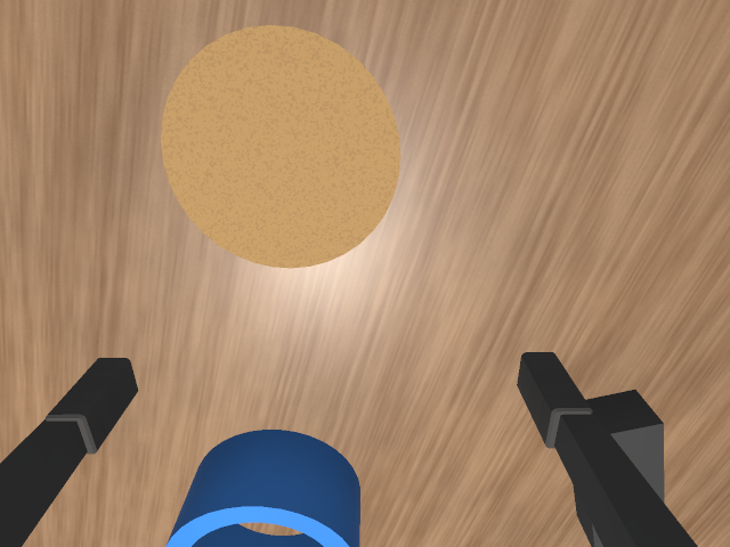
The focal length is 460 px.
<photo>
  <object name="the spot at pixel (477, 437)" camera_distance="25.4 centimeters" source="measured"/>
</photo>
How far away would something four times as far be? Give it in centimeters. 101.6 centimeters
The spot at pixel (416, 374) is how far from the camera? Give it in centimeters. Roughly 23.6 centimeters
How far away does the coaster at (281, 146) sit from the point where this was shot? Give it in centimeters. Roughly 18.5 centimeters
